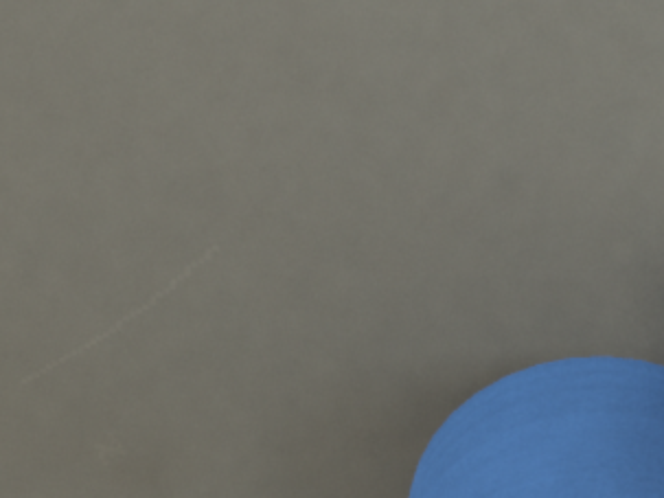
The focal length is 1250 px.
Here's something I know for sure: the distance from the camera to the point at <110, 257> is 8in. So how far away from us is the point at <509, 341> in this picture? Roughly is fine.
Roughly 8in.
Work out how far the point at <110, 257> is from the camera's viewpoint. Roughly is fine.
8in.
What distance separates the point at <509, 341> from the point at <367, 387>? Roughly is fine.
Roughly 1in.
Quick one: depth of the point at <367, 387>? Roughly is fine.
Roughly 8in.
